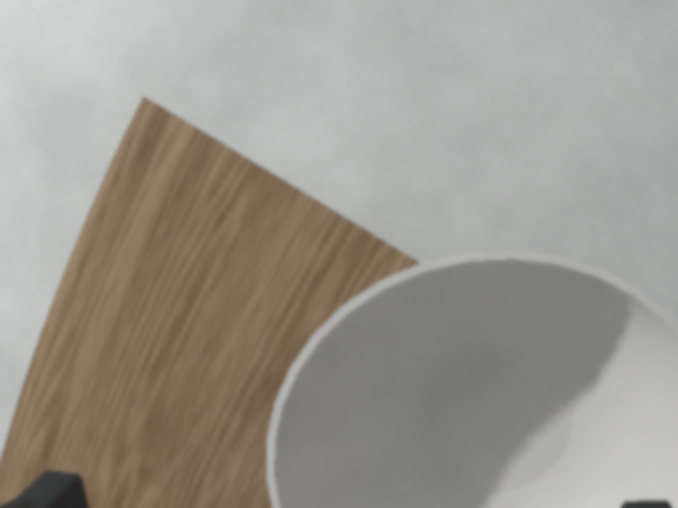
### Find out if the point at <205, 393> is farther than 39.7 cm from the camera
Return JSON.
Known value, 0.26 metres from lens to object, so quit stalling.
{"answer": false}

